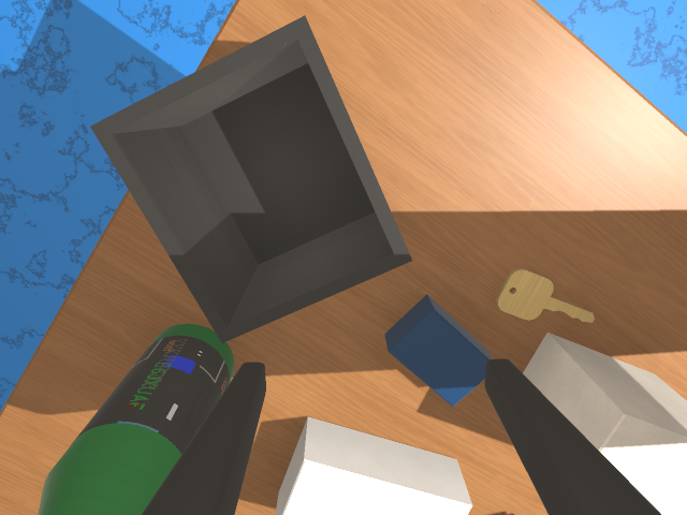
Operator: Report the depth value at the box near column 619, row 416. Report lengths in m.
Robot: 0.204 m.
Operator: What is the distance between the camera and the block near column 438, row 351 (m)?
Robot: 0.254 m.
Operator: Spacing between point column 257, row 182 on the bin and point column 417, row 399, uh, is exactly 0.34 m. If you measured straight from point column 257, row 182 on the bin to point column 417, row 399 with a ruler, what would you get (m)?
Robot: 0.34 m.
